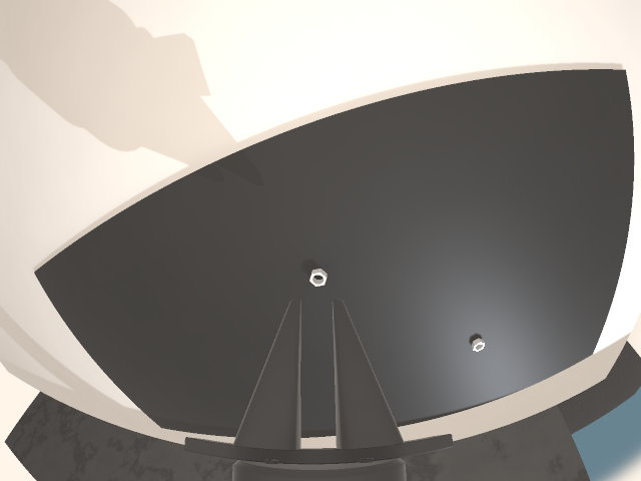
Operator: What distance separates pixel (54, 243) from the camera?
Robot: 193mm
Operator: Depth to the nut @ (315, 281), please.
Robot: 175mm
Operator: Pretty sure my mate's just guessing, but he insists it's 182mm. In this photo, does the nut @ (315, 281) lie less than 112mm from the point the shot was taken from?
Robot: nope
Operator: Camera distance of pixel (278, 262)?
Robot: 174mm
